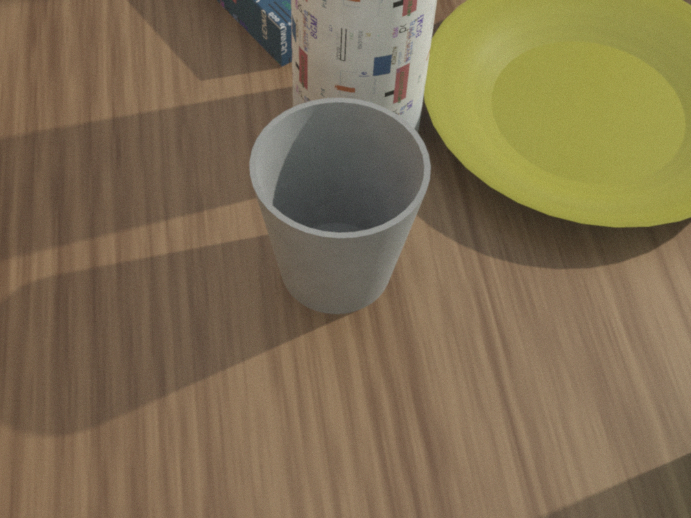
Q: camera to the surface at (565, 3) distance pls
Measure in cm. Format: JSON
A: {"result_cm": 64.7}
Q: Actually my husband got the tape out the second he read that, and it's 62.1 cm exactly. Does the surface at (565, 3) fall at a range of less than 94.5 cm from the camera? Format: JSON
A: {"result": true}
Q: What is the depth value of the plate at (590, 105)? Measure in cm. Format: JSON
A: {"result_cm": 58.6}
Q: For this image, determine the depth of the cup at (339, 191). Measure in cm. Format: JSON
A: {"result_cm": 51.6}
